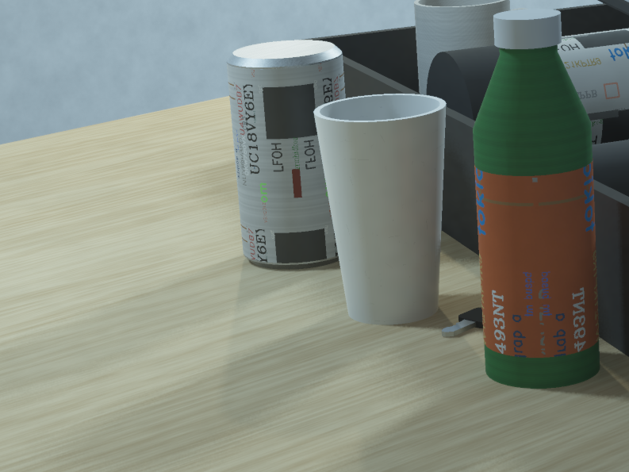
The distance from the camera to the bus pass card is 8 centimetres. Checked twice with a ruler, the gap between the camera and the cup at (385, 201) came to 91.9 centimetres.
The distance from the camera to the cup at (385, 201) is 91.9 centimetres.
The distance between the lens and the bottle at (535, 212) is 81.6 centimetres.
